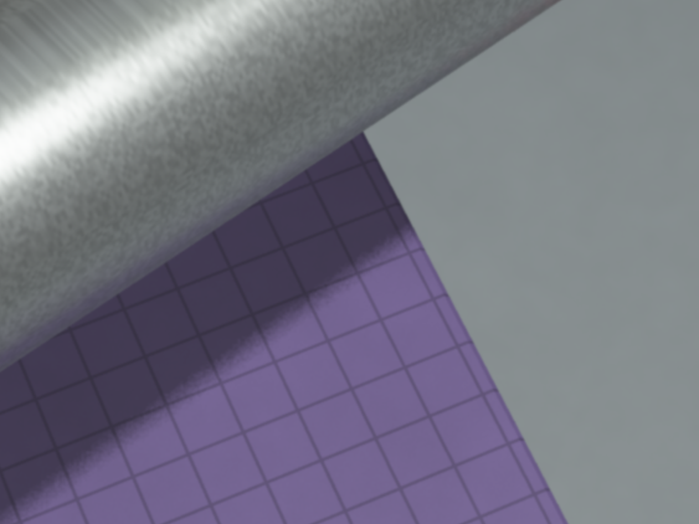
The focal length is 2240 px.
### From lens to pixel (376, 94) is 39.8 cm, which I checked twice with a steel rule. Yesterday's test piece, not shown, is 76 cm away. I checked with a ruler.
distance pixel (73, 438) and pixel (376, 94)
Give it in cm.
~41.9 cm

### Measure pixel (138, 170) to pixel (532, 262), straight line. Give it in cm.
~148.5 cm

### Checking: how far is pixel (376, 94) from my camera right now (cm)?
39.8 cm

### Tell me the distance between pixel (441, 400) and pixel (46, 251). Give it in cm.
~45.3 cm

